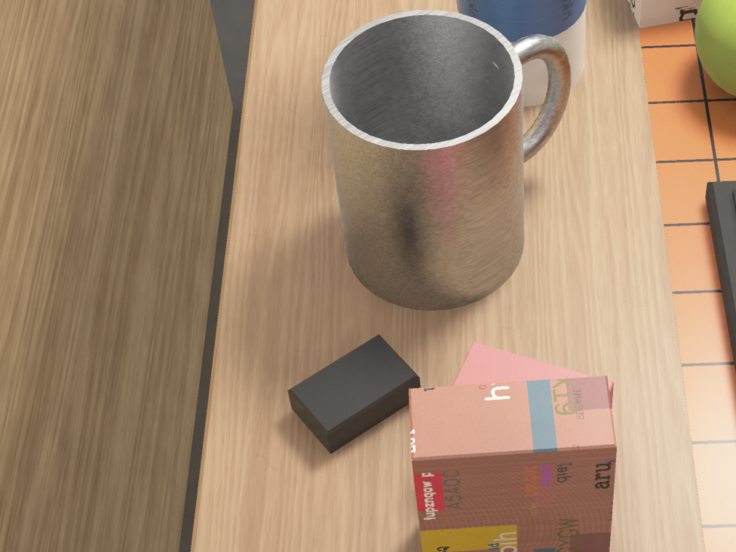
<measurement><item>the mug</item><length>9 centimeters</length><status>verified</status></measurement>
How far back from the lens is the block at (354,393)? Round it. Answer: 45 centimeters
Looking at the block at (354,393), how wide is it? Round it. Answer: 2 centimeters
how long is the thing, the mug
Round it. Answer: 9 centimeters
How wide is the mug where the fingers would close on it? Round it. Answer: 6 centimeters
